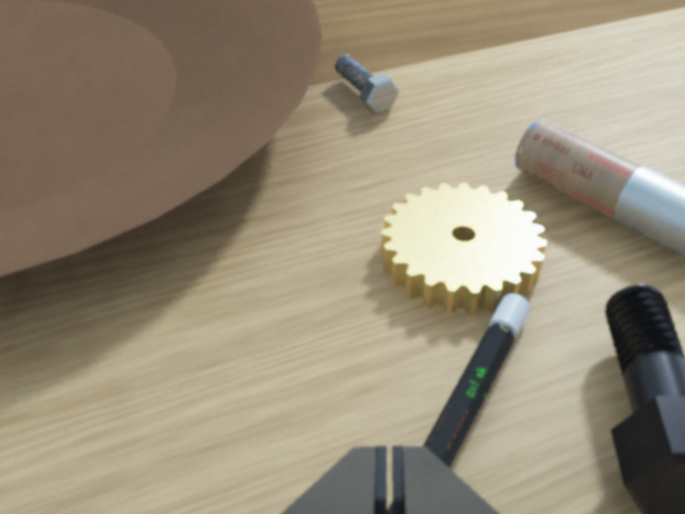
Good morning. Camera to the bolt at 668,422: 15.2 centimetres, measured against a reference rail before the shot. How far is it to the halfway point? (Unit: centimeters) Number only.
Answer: 7.6
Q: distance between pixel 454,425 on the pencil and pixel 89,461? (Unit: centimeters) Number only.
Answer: 7.5
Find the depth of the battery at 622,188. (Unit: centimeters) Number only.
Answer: 21.8
